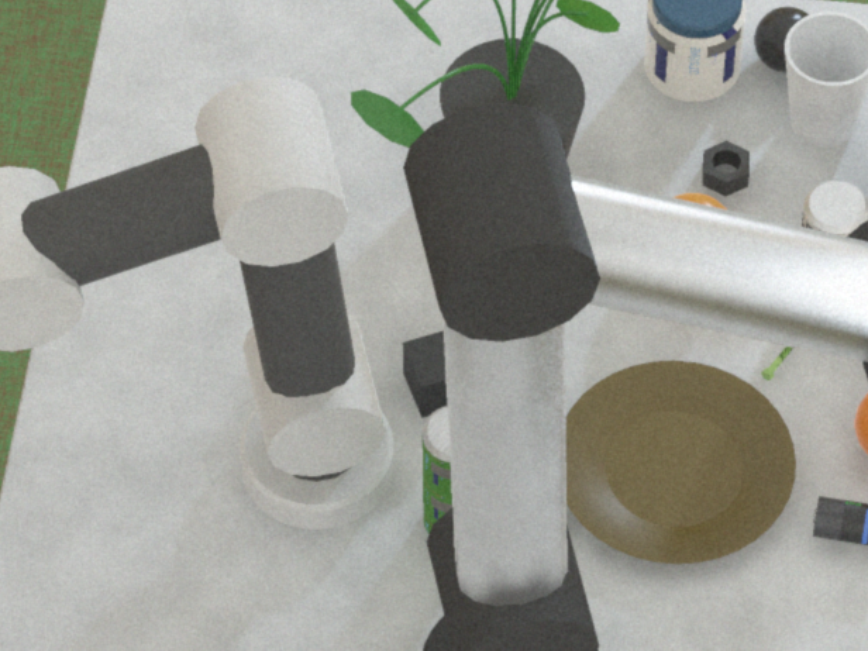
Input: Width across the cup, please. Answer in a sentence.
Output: The width across the cup works out to 0.2 feet.
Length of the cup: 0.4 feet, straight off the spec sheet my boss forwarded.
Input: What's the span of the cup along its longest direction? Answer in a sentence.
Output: Along its longest axis, the cup measures 0.4 feet.
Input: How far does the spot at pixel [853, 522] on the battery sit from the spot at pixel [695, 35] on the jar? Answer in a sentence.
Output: The spot at pixel [695, 35] on the jar and the spot at pixel [853, 522] on the battery are 1.6 feet apart.
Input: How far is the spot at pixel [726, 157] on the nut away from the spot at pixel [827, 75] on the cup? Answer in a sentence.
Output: From the spot at pixel [726, 157] on the nut to the spot at pixel [827, 75] on the cup it is 0.4 feet.
